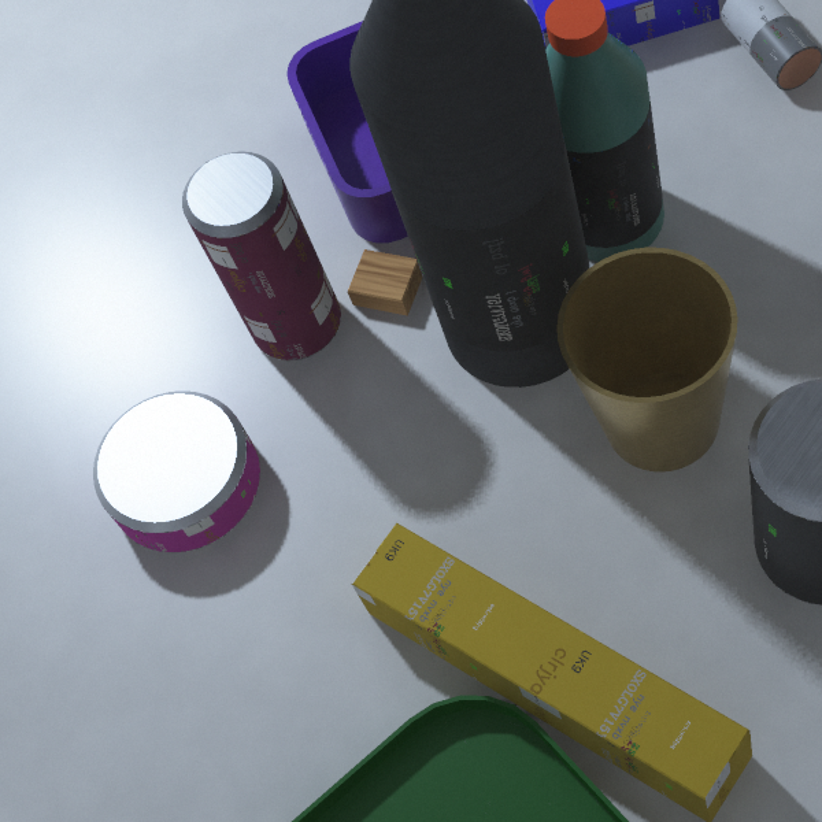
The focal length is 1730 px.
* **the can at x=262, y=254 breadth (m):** 0.052
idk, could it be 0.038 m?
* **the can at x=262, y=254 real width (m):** 0.052
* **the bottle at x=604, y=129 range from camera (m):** 0.882
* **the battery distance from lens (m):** 1.008
